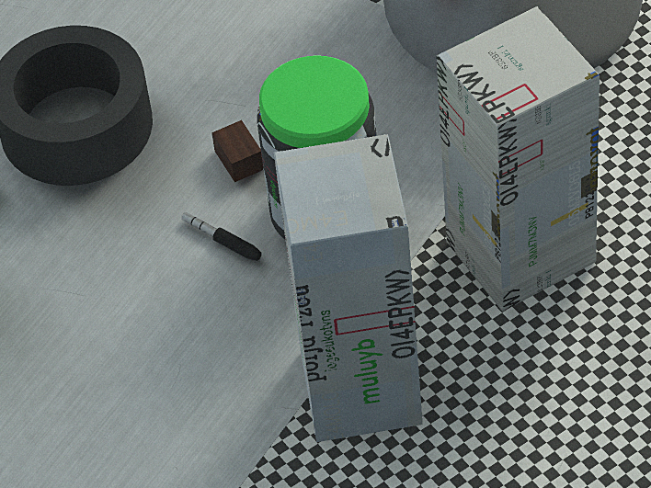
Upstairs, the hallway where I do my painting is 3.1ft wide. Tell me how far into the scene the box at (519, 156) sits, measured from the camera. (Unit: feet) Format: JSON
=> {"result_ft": 5.3}
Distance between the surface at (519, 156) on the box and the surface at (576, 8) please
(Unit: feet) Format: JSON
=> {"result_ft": 0.7}
